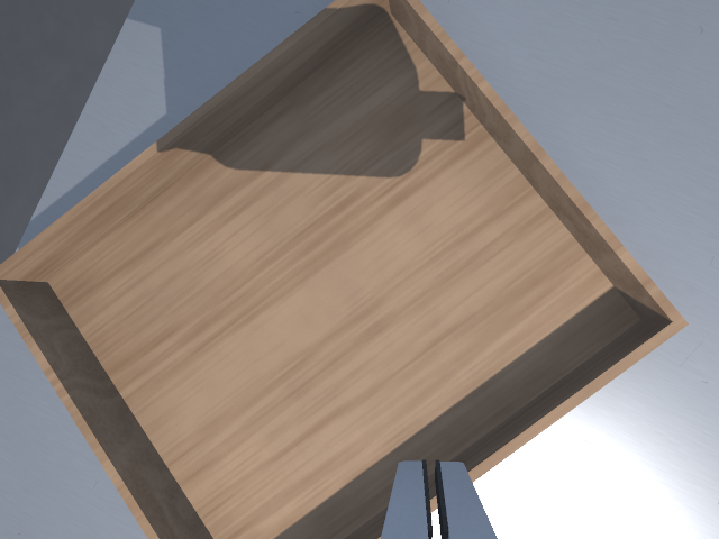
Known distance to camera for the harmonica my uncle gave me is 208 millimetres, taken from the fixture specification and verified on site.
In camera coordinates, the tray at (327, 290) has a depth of 296 millimetres.
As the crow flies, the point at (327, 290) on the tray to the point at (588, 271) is 154 millimetres.
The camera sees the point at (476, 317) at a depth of 281 millimetres.
